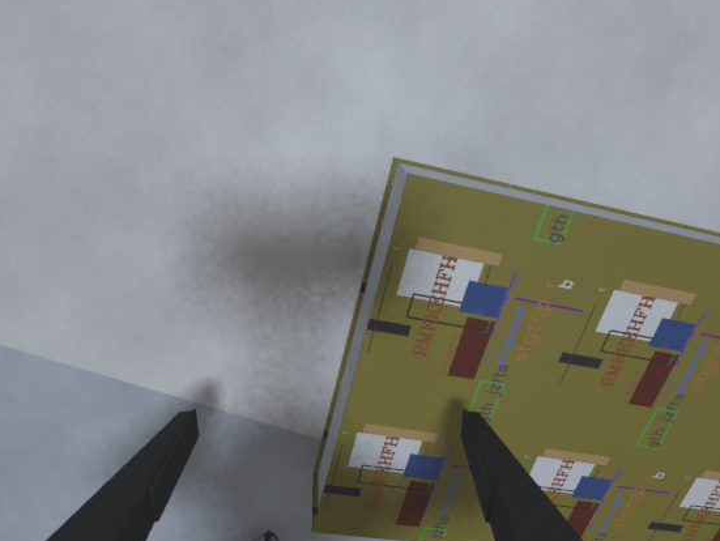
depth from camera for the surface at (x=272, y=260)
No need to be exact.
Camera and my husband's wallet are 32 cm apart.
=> 18 cm.
